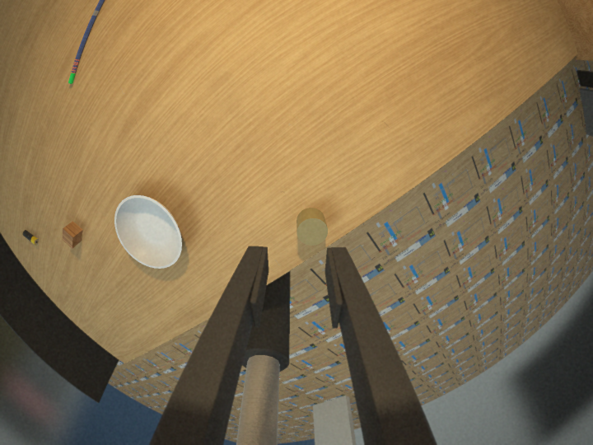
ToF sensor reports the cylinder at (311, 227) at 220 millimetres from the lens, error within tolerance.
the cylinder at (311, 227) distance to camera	220 millimetres
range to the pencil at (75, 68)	148 millimetres
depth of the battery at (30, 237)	241 millimetres
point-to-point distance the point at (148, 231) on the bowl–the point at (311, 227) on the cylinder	190 millimetres
